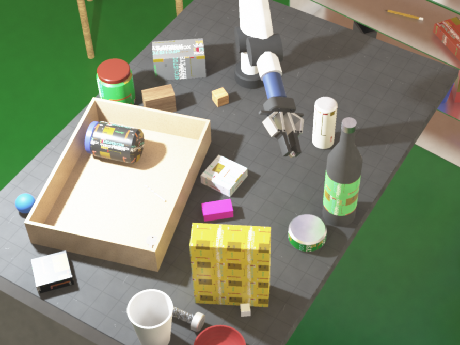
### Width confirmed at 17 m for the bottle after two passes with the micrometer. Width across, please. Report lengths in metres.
Roughly 0.07 m. The 17 m figure must have the wrong number or unit.

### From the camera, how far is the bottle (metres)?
about 1.89 m

